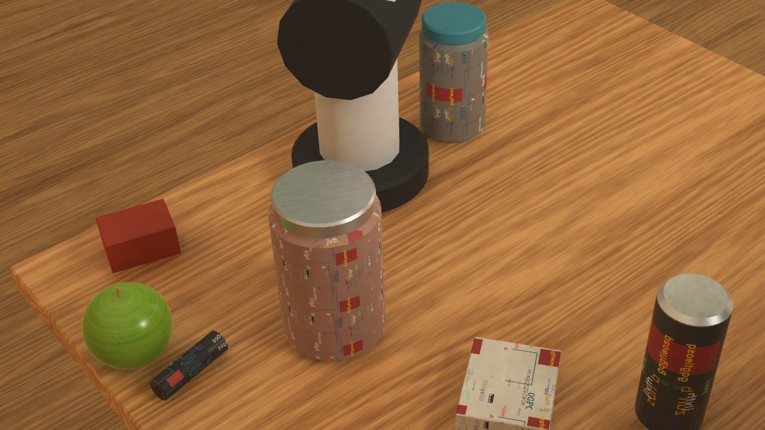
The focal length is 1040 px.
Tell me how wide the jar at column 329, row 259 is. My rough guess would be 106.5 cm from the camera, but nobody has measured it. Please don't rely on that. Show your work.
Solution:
Distance from the camera ≈ 82.9 cm
Edge pixels: (274, 263), (382, 258)
Span in pixels = sqrt((382 - 274)^2 + (263 - 258)^2) = 108 px
Physical span = distance from the camera * span in pixels / focal length = 82.9 * 108 / 1040 = 8.6 cm
